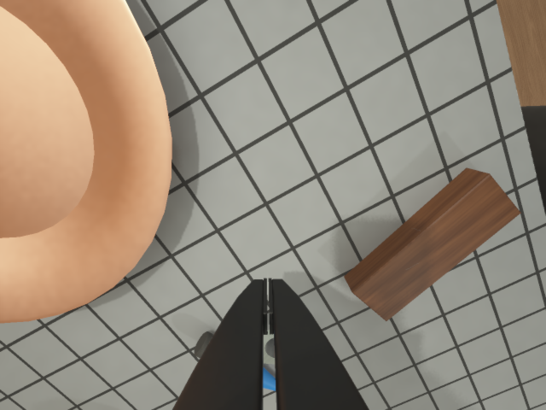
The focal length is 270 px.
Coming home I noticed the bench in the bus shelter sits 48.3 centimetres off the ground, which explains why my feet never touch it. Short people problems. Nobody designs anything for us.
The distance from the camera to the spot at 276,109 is 16 centimetres.
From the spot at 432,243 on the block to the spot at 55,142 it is 23.5 centimetres.
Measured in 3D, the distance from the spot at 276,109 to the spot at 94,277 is 15.3 centimetres.
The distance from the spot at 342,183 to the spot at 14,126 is 19.6 centimetres.
